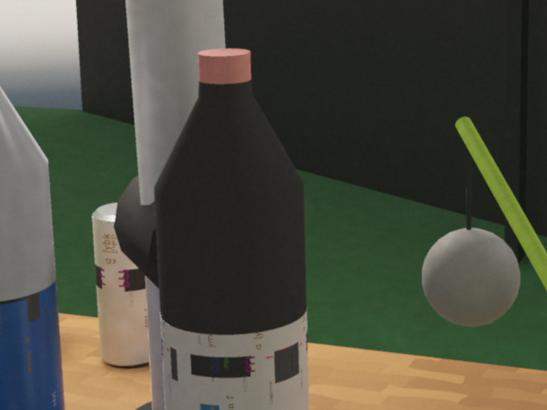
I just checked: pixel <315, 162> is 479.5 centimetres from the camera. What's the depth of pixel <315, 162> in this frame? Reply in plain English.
It's 479.5 centimetres away.
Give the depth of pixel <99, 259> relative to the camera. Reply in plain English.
That's 115.3 centimetres.
